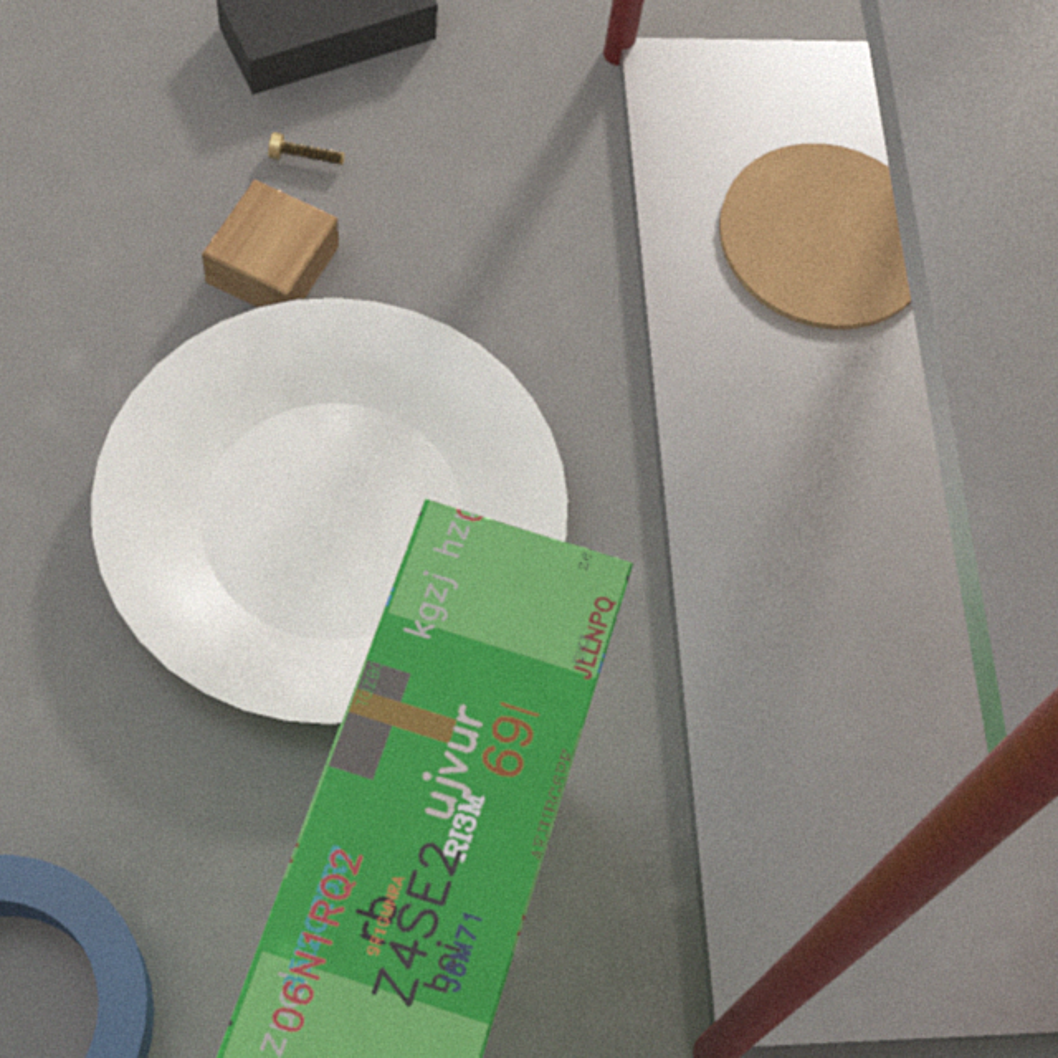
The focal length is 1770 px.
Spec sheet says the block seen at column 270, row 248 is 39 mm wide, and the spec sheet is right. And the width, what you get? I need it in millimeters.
39 mm.
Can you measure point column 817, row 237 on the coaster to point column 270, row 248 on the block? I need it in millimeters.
209 mm.
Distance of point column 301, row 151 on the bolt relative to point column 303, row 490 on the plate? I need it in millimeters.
145 mm.
